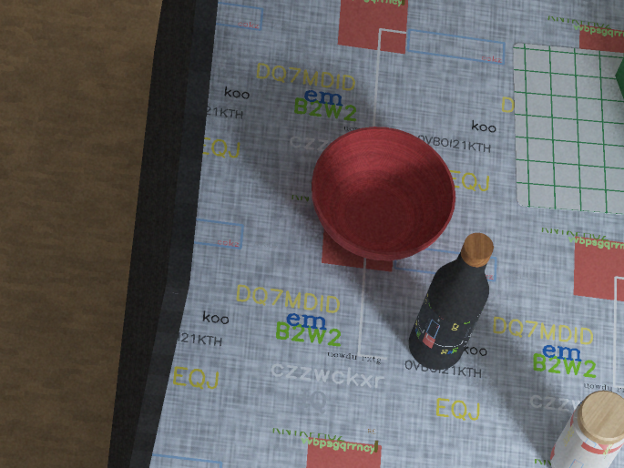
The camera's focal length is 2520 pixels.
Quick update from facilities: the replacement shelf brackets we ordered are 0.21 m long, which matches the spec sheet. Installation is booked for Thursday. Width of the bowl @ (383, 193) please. 0.16 m.
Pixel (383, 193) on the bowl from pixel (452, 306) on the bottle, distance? 0.25 m.
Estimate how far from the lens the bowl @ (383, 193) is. 2.77 m.
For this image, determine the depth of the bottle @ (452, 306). 2.57 m.
